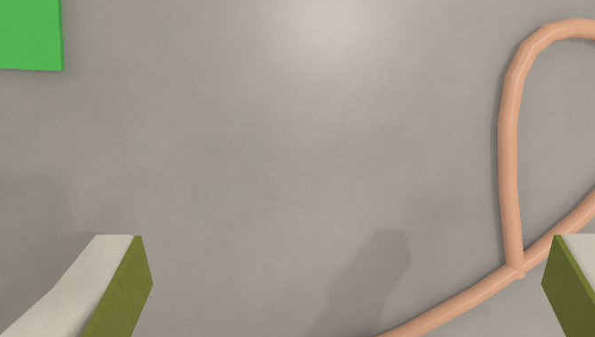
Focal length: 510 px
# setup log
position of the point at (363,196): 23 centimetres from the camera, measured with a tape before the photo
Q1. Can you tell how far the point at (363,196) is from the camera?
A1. 23 centimetres

